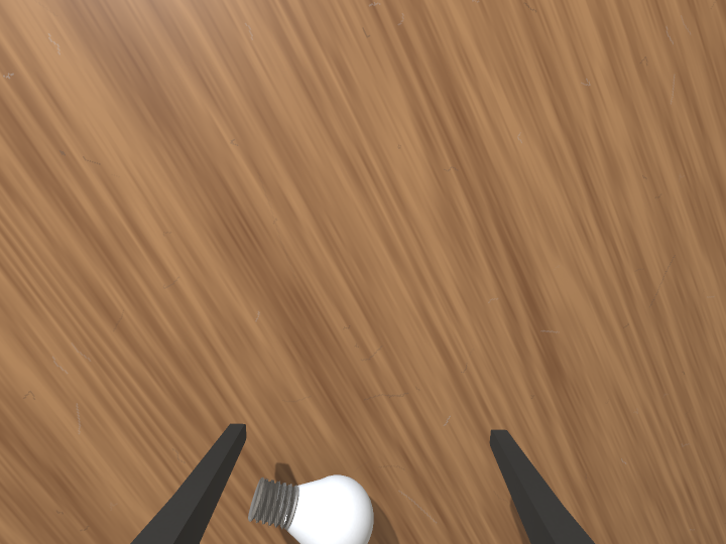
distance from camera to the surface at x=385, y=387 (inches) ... 6
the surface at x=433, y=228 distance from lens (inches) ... 6
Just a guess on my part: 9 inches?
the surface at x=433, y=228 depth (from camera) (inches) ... 6
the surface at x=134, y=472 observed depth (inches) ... 5
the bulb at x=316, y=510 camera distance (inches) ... 5
